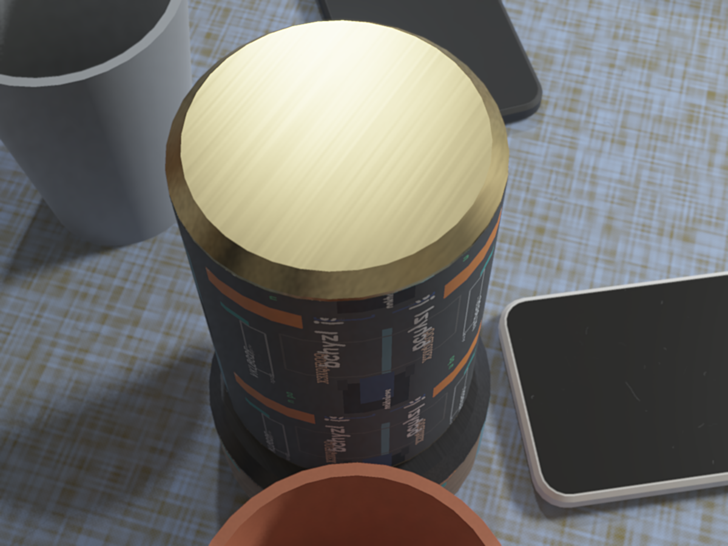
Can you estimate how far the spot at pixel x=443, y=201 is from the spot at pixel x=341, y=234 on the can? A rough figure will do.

They're about 2 cm apart.

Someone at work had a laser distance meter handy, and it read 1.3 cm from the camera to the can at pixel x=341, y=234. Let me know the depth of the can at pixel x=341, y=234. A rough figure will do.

That 1.3 cm doesn't fit this picture. I'd estimate 22 cm.

